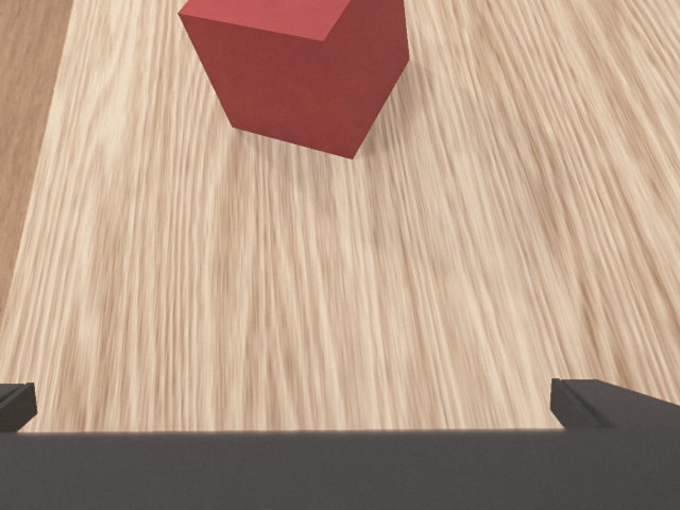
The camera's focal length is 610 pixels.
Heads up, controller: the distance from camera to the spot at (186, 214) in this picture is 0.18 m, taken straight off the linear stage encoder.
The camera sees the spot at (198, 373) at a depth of 0.15 m.
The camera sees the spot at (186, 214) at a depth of 0.18 m.
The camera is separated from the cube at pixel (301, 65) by 0.15 m.
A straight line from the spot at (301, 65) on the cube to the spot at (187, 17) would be 0.03 m long.
